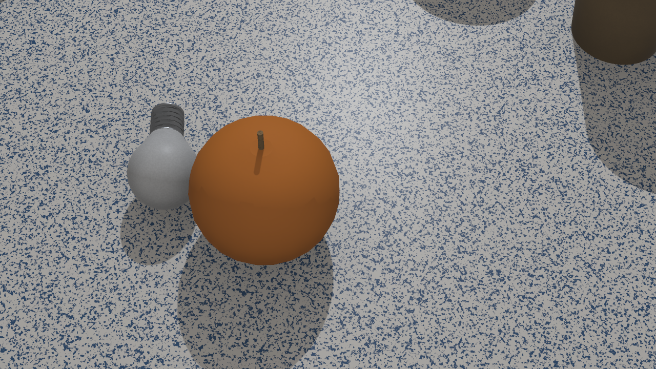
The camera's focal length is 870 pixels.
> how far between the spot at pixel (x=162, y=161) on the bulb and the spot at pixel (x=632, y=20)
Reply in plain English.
Approximately 25.3 cm.
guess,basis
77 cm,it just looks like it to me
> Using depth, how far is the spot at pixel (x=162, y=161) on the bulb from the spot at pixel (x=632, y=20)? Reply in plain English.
It's about 25.3 cm.
